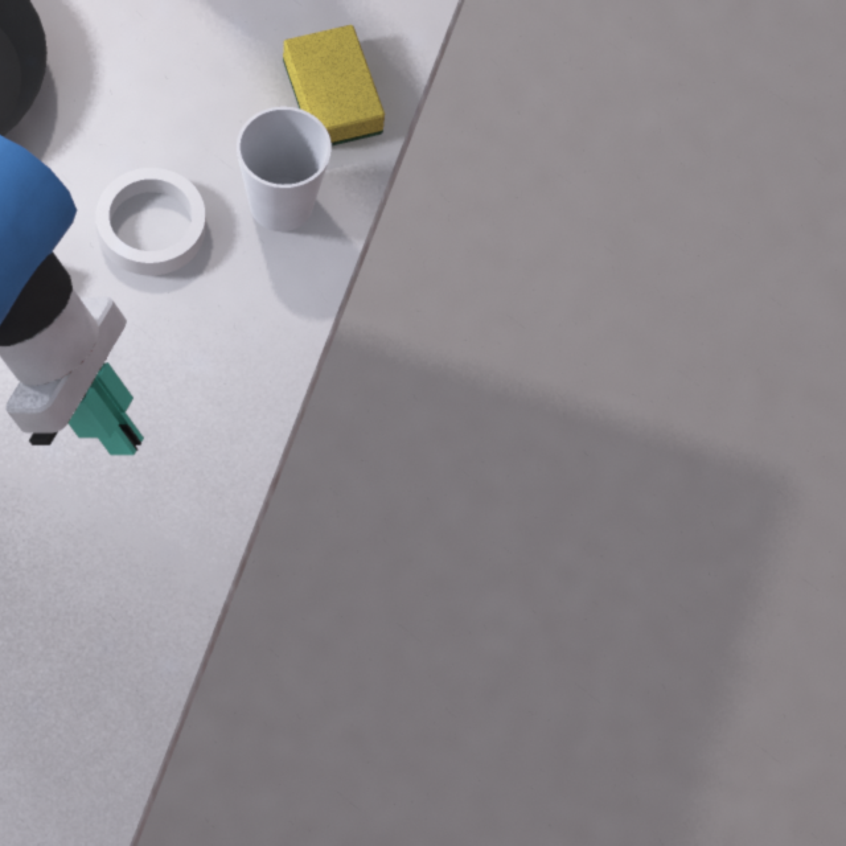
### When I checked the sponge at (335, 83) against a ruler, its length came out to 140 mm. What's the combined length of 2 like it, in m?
0.28m

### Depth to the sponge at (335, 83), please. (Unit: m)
2.93m

